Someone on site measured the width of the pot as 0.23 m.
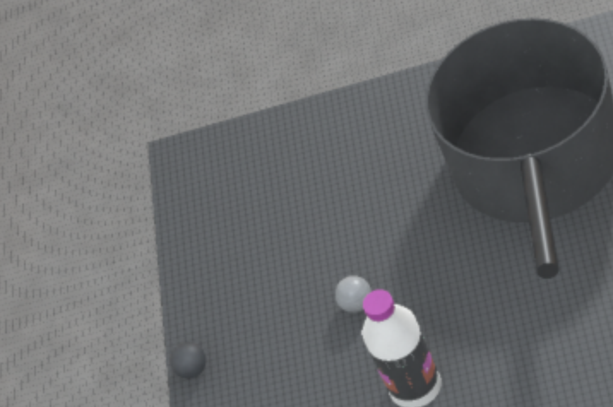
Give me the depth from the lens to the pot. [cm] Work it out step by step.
Physical size ≈ 23.0 cm (given)
Edge pixels: (455, 45), (598, 191)
Size in pixels = √((598 - 455)² + (191 - 45)²) = 204 px
Focal length ≈ 1970 px
Depth = focal length · physical size / size in pixels = 1970 · 23.0 / 204 = 222.1 cm
